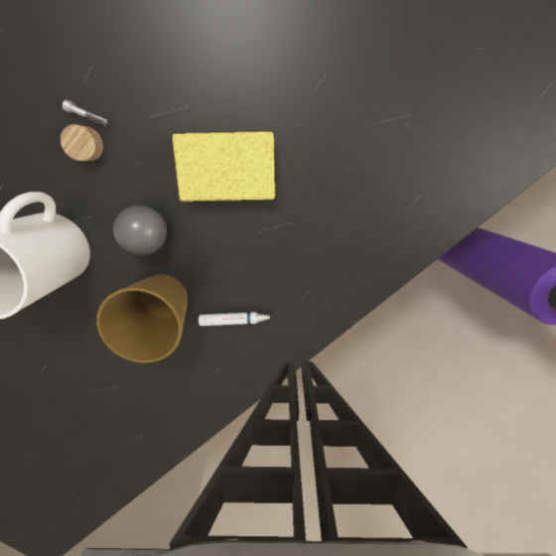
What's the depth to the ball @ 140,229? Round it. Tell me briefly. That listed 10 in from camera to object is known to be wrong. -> The depth is 14 in.
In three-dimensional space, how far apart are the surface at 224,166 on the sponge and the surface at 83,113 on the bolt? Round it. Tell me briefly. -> Roughly 6 in in a straight line.
